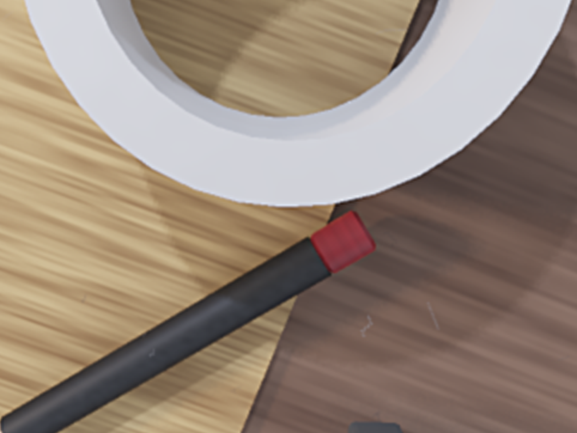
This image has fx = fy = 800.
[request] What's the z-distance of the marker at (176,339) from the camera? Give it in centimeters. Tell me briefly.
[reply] About 19.8 cm.
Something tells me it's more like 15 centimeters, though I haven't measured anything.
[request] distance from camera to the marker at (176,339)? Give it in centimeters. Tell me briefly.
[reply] 19.8 cm from the camera.
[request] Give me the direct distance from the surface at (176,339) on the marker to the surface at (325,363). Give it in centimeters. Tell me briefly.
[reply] ~4.3 cm
